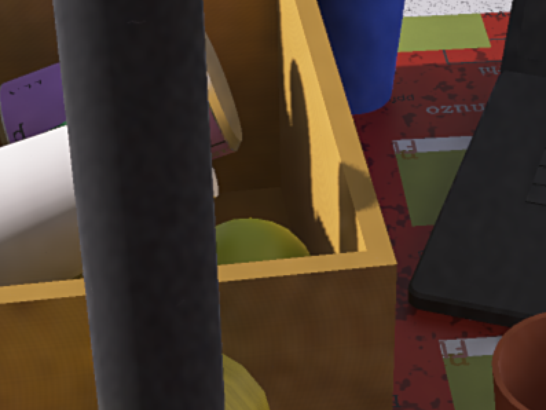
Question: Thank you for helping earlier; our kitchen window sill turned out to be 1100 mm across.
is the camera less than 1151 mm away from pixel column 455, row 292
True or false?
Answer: true

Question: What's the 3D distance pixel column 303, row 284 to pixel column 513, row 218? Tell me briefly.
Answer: Just about 314 mm.

